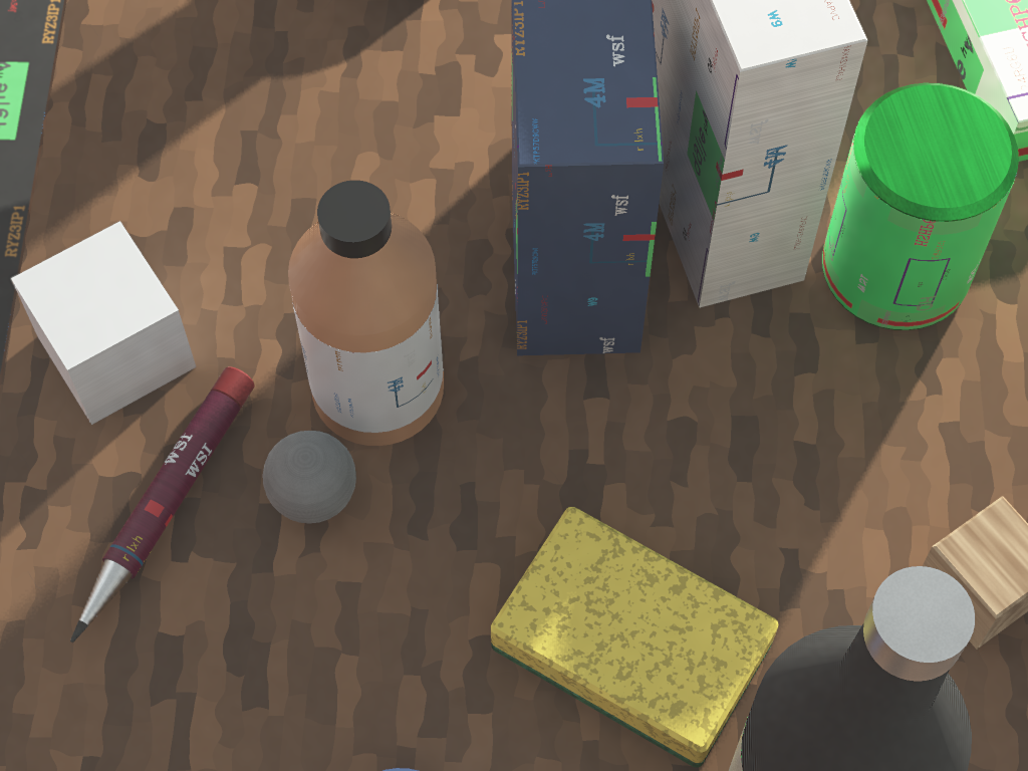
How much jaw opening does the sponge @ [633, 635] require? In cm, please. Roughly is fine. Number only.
7
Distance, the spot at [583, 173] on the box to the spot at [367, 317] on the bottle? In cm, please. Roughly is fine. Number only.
11
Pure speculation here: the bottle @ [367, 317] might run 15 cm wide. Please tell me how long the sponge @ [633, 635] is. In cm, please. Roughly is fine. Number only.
11
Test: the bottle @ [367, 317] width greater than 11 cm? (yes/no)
No
